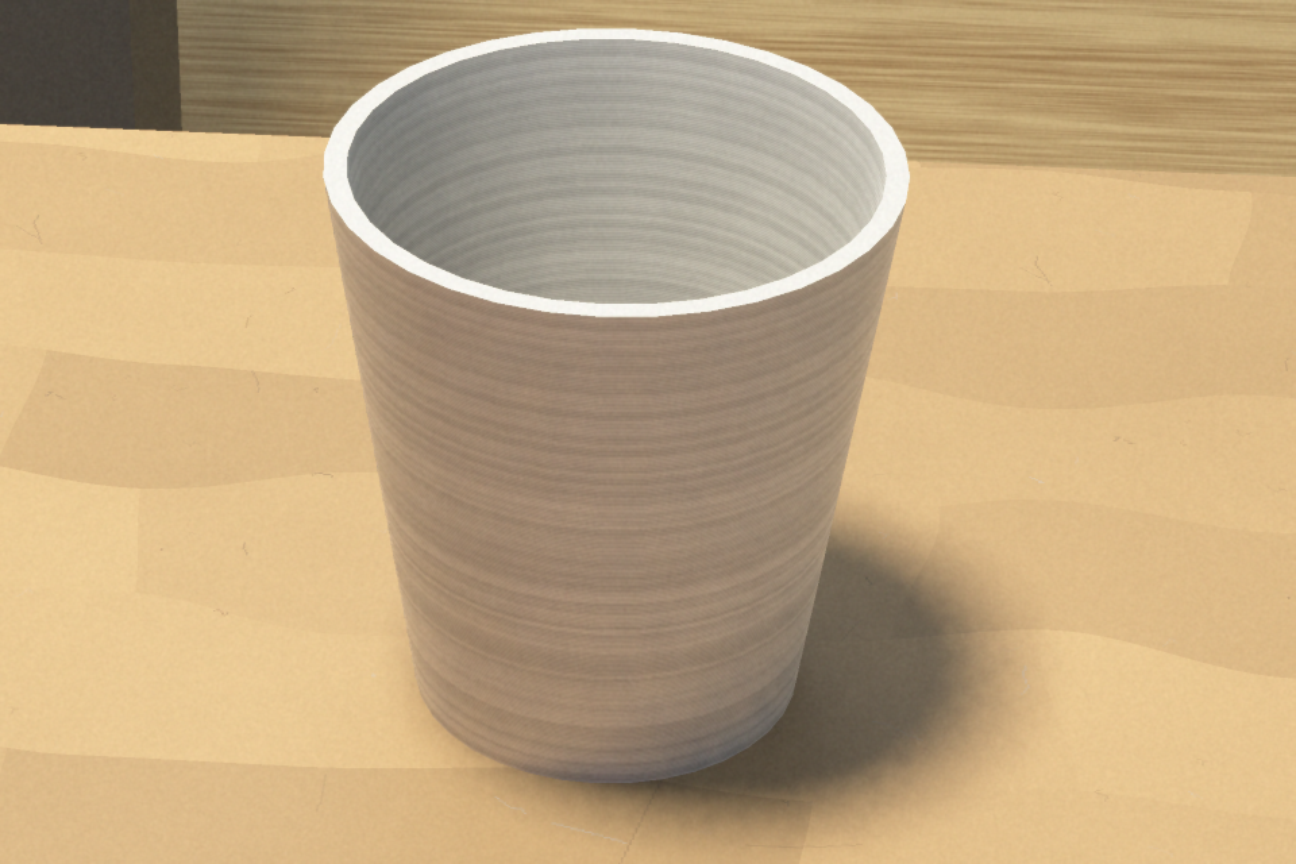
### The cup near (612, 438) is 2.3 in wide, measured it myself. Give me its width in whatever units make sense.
2.3 in wide.

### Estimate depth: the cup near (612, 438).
Depth: 18.8 in.

